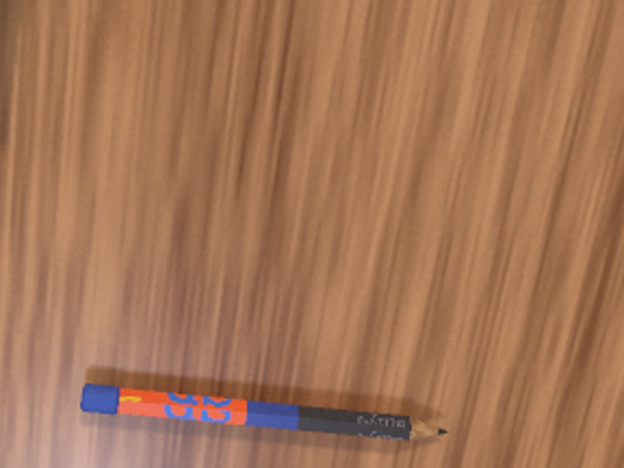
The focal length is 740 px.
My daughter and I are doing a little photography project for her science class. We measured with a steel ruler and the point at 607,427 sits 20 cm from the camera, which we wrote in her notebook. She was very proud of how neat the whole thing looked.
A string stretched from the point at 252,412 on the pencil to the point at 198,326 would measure 2.4 cm.
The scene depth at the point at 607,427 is 20 cm.
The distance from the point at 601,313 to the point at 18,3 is 15.3 cm.
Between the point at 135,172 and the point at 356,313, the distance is 6.2 cm.
